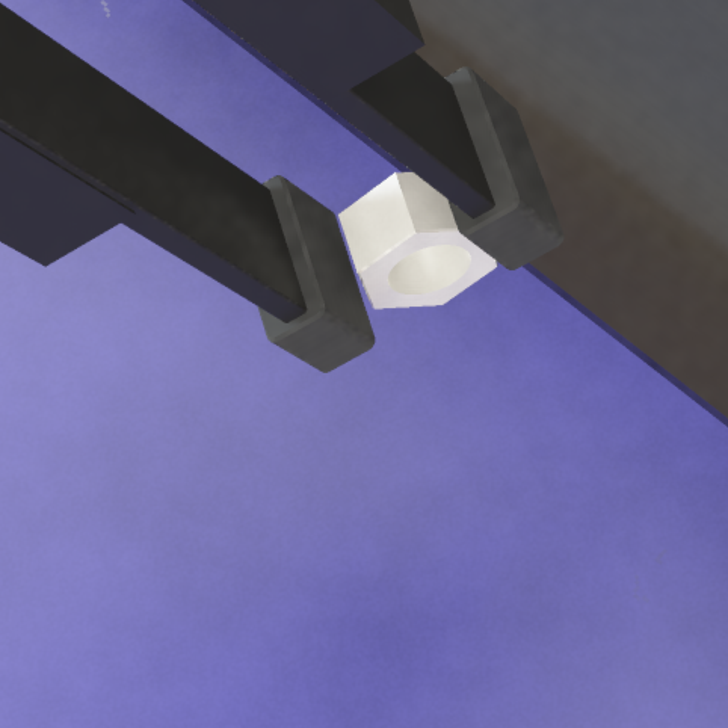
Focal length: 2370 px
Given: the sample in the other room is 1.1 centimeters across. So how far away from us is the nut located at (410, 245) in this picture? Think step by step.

True size ≈ 1.6 cm
Opposite edges: (361, 282), (452, 214)
Apparent size = √((452 - 361)² + (282 - 214)²) = 114 px
Depth = focal length · true size / apparent size = 2370 · 1.6 / 114 = 33.3 cm
